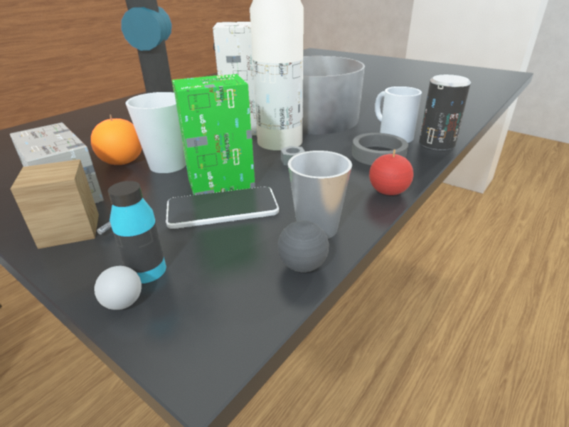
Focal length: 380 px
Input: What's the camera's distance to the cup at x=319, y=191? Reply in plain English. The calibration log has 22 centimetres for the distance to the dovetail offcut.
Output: It's 43 centimetres away.
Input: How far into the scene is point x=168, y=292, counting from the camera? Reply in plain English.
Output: I'd estimate 41 centimetres.
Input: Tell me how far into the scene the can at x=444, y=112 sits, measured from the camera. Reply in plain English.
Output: Depth: 66 centimetres.
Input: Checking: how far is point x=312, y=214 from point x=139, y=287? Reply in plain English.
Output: Around 21 centimetres.
